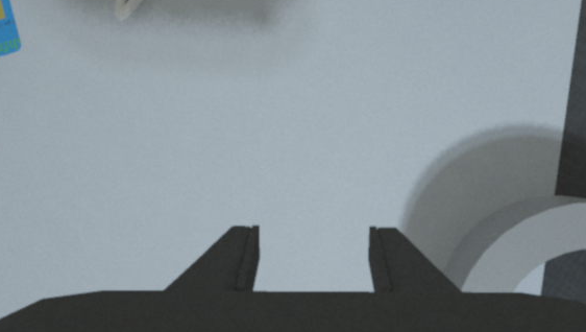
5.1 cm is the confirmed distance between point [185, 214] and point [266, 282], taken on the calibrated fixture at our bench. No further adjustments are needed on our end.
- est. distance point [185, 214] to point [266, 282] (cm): 5.1
